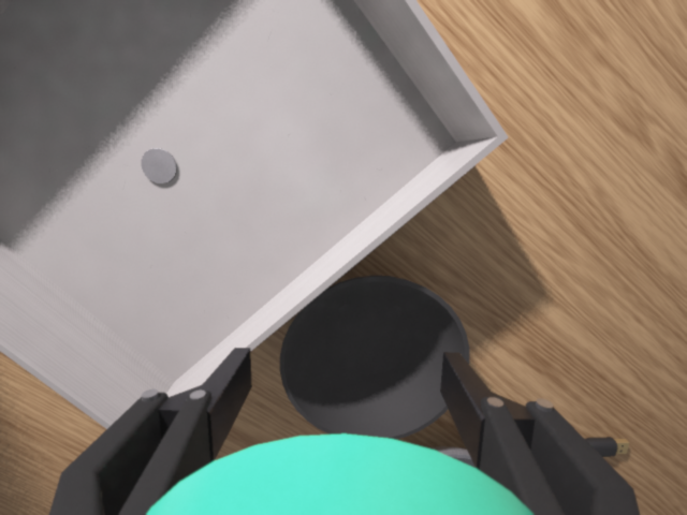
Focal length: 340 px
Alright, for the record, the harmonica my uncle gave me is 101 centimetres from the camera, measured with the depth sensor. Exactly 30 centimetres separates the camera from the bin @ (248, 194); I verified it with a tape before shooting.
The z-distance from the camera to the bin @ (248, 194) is 30 centimetres.
